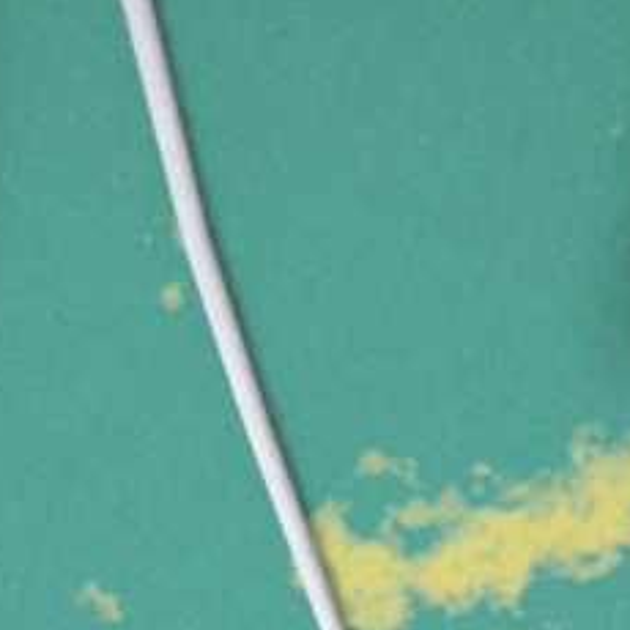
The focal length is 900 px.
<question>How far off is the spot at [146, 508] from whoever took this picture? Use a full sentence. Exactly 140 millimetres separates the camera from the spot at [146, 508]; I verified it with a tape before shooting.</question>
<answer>The spot at [146, 508] sits 140 millimetres from the camera.</answer>
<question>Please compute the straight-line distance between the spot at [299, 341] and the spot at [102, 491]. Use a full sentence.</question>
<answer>The vector from the spot at [299, 341] to the spot at [102, 491] has a length of 40 millimetres.</answer>
